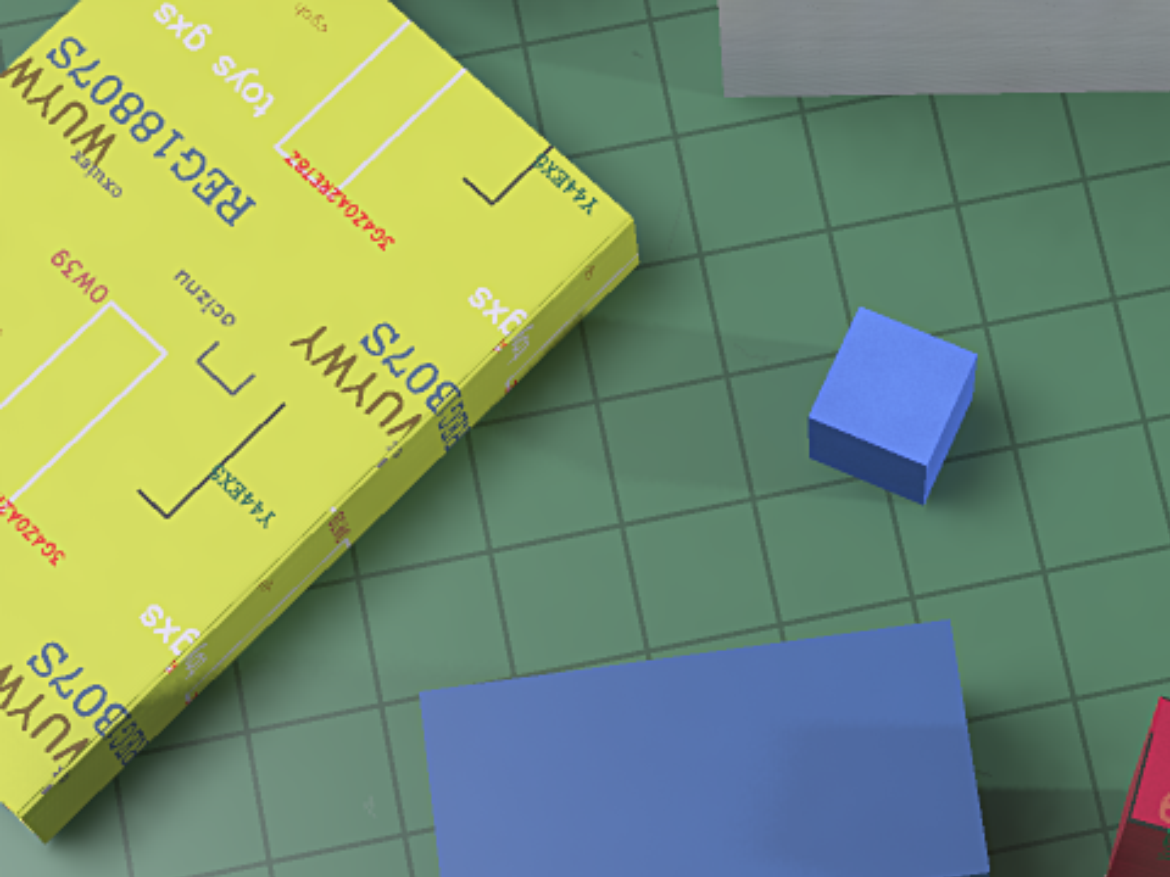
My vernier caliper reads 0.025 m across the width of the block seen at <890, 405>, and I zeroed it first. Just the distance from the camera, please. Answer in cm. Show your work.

Physical size = 2.5 cm (as stated)
Endpoints: (827, 378), (953, 431)
Size in pixels = √((953 - 827)² + (431 - 378)²) = 137 px
Focal length ≈ 3750 px
Distance from the camera = focal length · physical size / size in pixels = 3750 · 2.5 / 137 = 68.4 cm
